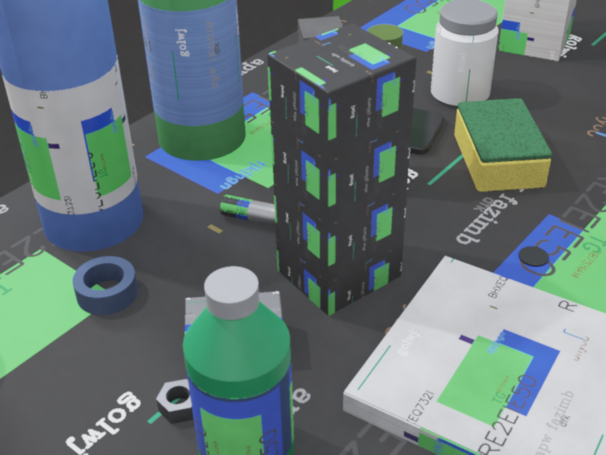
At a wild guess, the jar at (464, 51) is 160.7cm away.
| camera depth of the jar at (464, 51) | 86.3cm |
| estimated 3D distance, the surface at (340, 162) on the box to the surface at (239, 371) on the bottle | 17.2cm |
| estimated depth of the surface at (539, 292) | 66.1cm |
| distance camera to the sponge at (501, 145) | 78.4cm |
